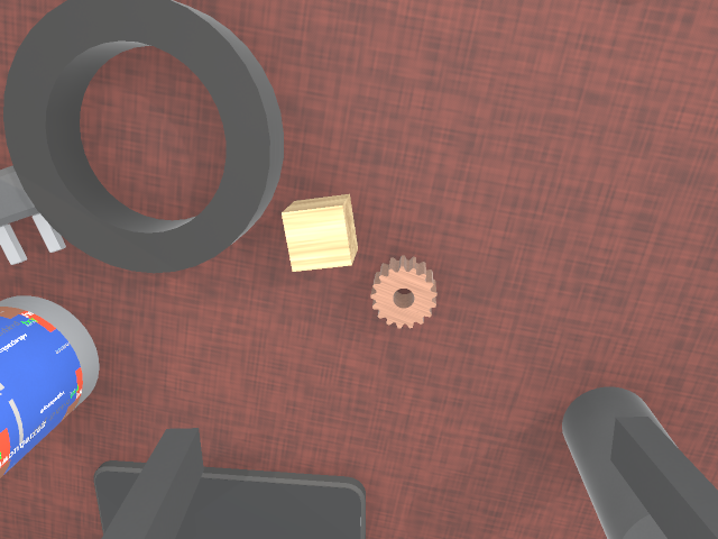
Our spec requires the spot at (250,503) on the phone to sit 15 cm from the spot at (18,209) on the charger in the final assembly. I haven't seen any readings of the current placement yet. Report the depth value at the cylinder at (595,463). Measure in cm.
23 cm
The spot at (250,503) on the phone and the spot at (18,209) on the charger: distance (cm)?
19 cm
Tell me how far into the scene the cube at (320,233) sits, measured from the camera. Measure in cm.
22 cm
